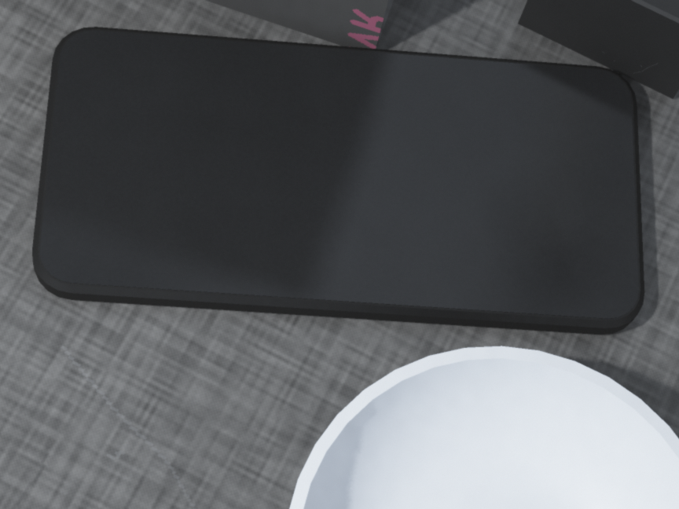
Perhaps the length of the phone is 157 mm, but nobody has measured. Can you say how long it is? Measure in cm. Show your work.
Depth ≈ 41.6 cm
Edges: (42, 160), (640, 200)
Span in the image = √((640 - 42)² + (200 - 160)²) = 599 px
Focal length ≈ 1630 px
Actual span = depth · span in the image / focal length = 41.6 · 599 / 1630 = 15.3 cm
